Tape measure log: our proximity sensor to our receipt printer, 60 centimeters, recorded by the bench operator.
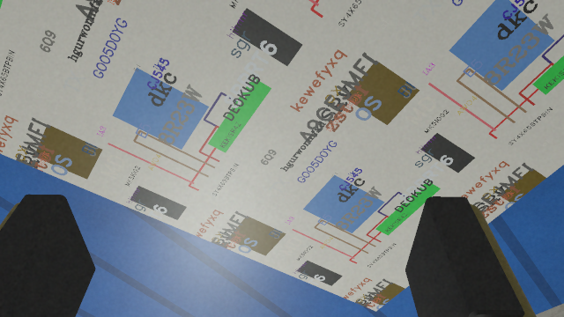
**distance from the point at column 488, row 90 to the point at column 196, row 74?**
10.9 centimeters

